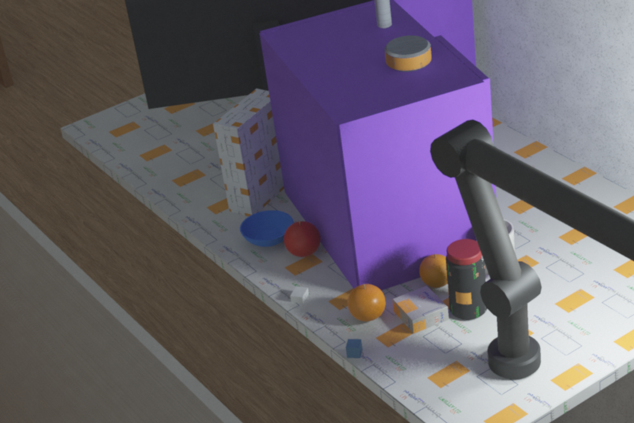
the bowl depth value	279 centimetres
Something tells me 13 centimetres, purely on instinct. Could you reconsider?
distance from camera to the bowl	279 centimetres
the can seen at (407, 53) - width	8 centimetres
